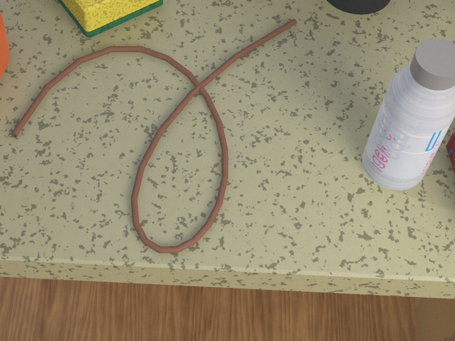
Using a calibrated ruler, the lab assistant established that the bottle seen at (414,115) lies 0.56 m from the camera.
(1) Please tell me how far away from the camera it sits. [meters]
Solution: 0.56
